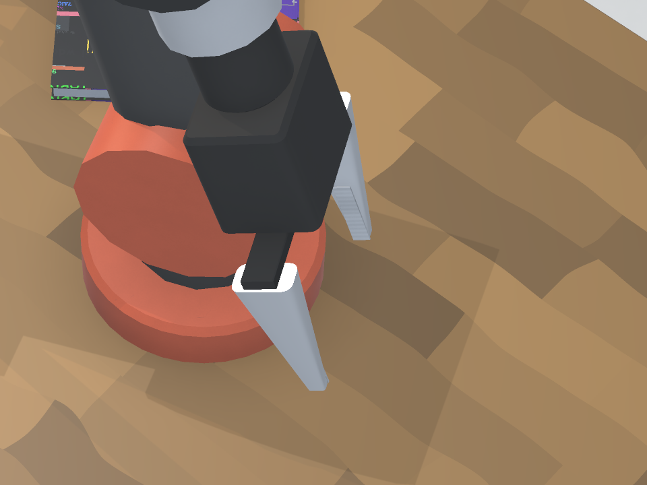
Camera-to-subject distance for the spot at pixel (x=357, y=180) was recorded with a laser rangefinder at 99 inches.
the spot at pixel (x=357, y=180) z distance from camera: 99 inches
